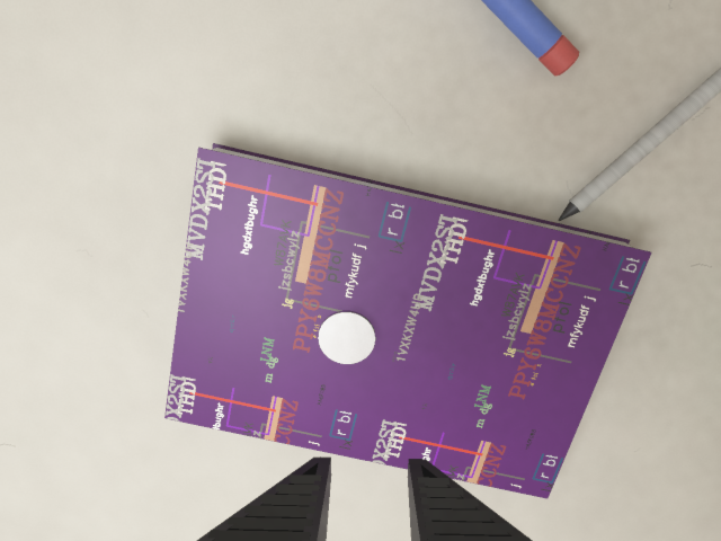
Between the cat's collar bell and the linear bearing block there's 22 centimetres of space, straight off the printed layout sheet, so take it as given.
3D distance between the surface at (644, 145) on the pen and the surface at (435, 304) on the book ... 11 centimetres.
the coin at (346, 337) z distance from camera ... 23 centimetres.
